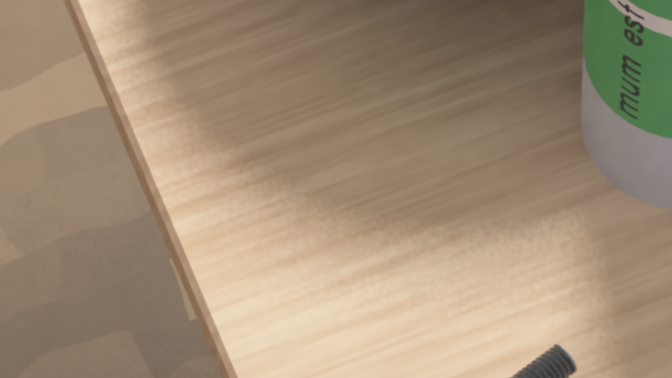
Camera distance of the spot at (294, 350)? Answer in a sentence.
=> Relative to the camera, the spot at (294, 350) sits at a depth of 784 mm.
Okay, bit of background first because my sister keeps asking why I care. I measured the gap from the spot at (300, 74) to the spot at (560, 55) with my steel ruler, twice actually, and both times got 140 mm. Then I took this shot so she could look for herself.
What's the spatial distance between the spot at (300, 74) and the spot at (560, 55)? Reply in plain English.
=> Straight-line distance, the spot at (300, 74) to the spot at (560, 55): 140 mm.
